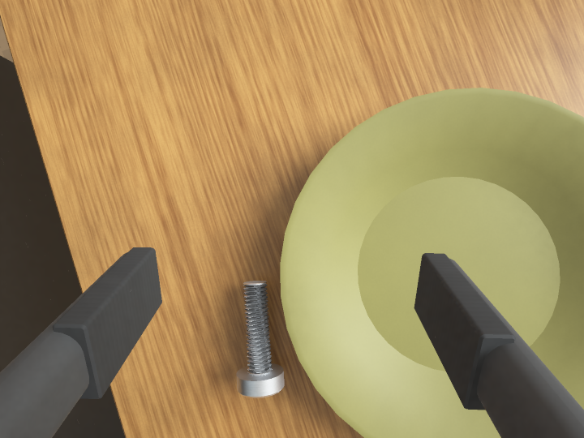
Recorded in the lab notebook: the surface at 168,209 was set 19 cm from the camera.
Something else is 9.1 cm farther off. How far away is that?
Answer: That comes to 28.1 cm.
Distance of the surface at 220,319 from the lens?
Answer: It's 18.5 cm away.
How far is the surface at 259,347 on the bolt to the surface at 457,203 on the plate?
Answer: It comes to 11.5 cm.
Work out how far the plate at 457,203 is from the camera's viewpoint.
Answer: It's 17.3 cm away.
